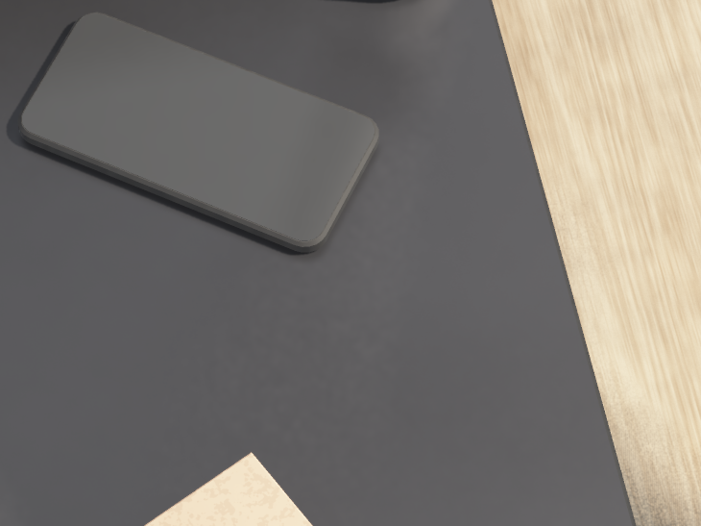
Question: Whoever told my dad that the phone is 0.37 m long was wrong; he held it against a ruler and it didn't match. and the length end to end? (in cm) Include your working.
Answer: Distance from the camera ≈ 147.1 cm
Endpoints: (47, 68), (352, 192)
Apparent size = √((352 − 47)² + (192 − 68)²) = 329 px
Focal length ≈ 3280 px
Physical size = distance from the camera × apparent size ÷ focal length = 147.1 × 329 ÷ 3280 = 14.8 cm
